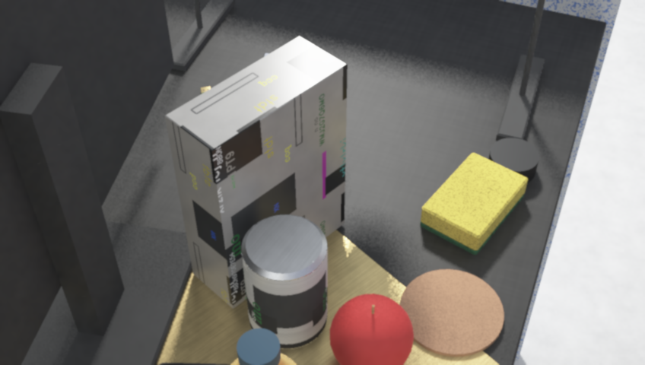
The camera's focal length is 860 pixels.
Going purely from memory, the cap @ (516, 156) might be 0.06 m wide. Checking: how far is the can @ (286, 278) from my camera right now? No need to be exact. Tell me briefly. Approximately 0.71 m.
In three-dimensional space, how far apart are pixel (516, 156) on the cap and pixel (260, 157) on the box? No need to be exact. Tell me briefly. Close to 0.34 m.
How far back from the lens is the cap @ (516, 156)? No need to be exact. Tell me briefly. 0.94 m, roughly.
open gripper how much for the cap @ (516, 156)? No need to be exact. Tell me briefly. Close to 0.05 m.
